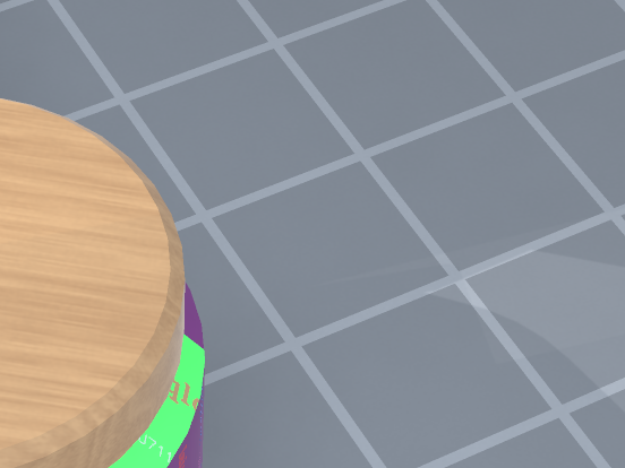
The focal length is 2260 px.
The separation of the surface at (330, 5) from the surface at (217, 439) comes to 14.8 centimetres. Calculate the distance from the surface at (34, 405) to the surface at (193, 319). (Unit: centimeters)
~5 centimeters
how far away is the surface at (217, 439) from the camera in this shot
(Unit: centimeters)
~51.5 centimeters
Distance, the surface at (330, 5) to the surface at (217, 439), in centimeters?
14.8 centimeters
